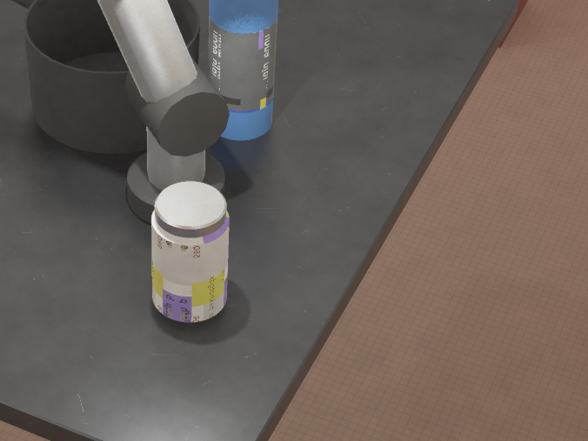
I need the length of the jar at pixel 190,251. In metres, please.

0.14 meters

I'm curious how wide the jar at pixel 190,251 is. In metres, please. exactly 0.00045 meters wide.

0.00045 meters can't be right. It looks like about 0.07 meters.

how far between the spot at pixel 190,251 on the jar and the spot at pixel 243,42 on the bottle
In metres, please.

0.3 meters

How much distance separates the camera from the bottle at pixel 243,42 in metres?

1.69 meters

